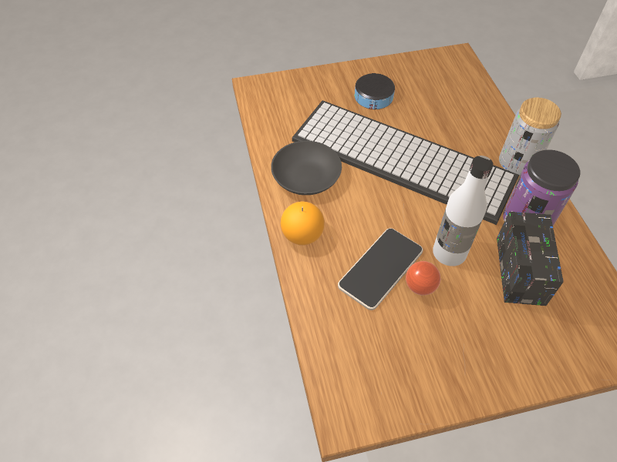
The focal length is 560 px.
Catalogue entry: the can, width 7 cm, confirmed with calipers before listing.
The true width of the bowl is 11 cm.
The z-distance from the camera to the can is 101 cm.
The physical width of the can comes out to 7 cm.
